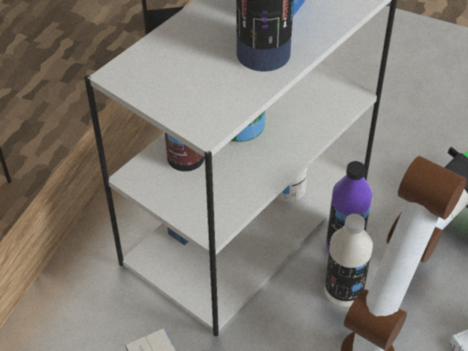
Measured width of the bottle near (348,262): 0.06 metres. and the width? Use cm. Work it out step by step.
Real size ≈ 6.0 cm (as stated)
Answer: 6.0 cm
